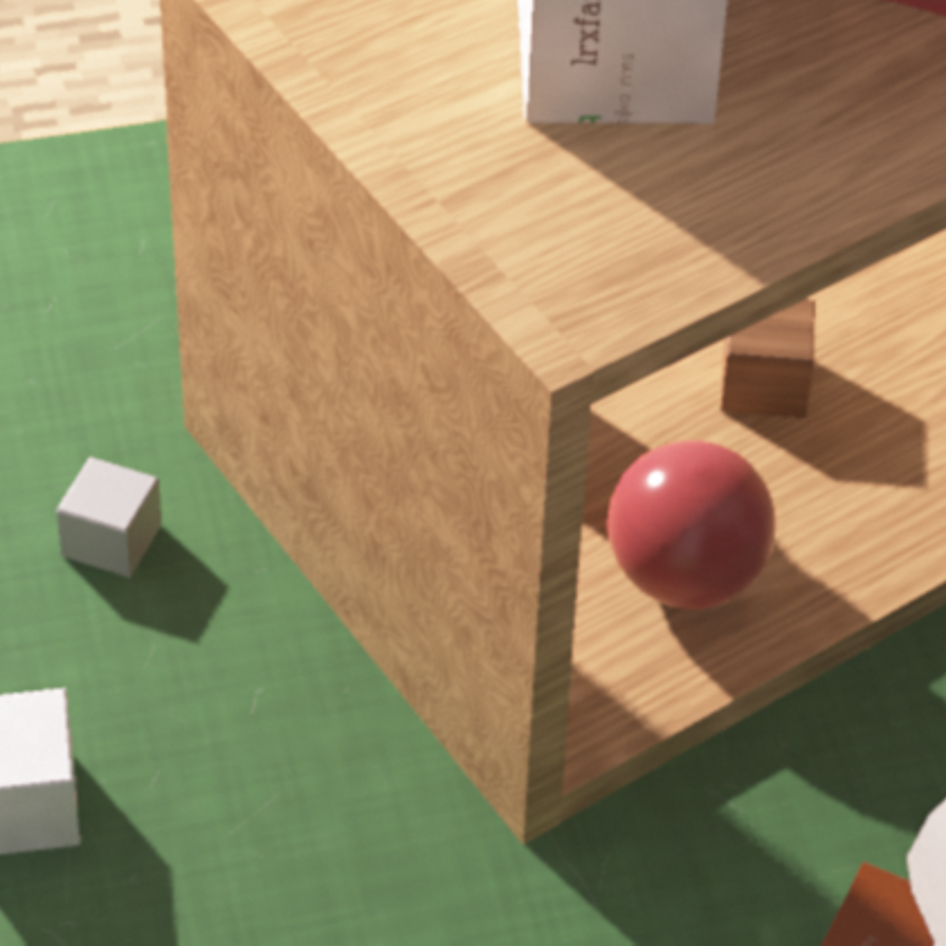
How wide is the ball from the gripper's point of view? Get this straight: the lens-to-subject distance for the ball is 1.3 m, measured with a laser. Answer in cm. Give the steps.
Distance ≈ 130.0 cm (given)
Edges: (610, 524), (776, 524)
Size in the image = 776 − 610 = 166 px
Focal length ≈ 3250 px
Actual size = distance × size in the image / focal length = 130.0 × 166 / 3250 = 6.6 cm
